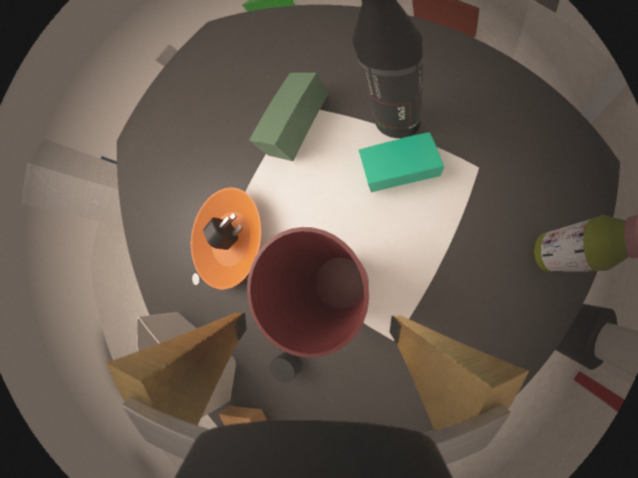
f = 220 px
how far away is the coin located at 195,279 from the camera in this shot ~0.323 metres
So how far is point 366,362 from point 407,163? ~0.225 metres
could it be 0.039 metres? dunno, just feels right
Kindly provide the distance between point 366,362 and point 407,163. ~0.225 metres
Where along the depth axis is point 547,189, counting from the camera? ~0.155 metres
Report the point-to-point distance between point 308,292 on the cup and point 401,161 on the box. ~0.17 metres
